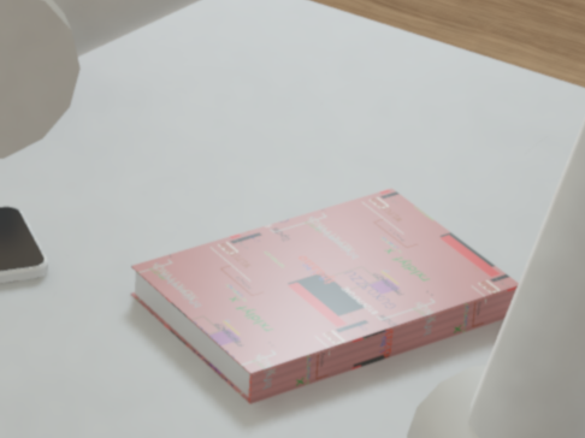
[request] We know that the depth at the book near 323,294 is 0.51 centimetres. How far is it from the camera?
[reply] It looks closer to 144.1 centimetres, so I'd double-check that 0.51 centimetres.
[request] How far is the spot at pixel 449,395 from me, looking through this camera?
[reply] 116.6 centimetres
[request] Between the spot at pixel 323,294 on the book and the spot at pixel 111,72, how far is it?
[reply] 32.1 centimetres
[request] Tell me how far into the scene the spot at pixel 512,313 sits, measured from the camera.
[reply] 112.2 centimetres
